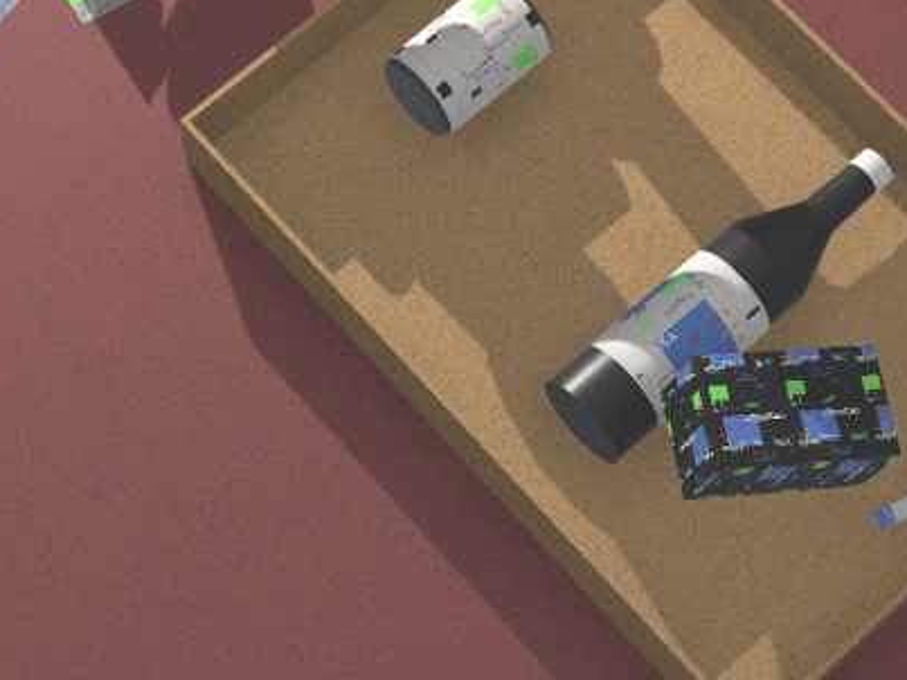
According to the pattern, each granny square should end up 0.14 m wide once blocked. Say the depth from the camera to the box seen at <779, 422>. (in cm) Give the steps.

True size ≈ 15.1 cm
Edge pixels: (670, 430), (890, 411)
Apparent size = √((890 - 670)² + (430 - 411)²) = 221 px
Focal length ≈ 2750 px
Depth = focal length × true size / apparent size = 2750 × 15.1 / 221 = 187.9 cm
